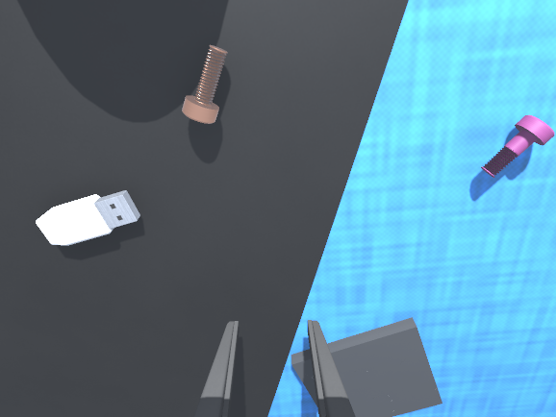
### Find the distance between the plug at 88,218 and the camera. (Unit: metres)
0.129

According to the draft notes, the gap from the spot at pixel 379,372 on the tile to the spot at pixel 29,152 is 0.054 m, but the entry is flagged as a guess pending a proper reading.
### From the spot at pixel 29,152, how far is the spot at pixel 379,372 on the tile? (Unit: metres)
0.186

